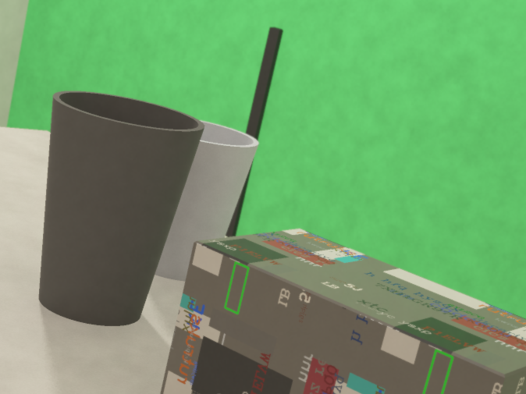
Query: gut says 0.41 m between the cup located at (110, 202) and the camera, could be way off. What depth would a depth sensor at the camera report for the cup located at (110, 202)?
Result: 0.55 m.
